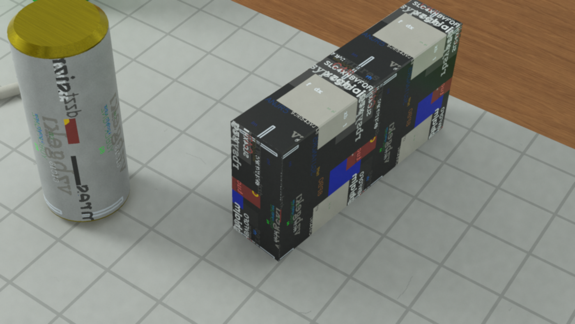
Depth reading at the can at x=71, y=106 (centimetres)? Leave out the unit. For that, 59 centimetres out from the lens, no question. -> 59
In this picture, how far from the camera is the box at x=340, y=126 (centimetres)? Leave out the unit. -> 61.7
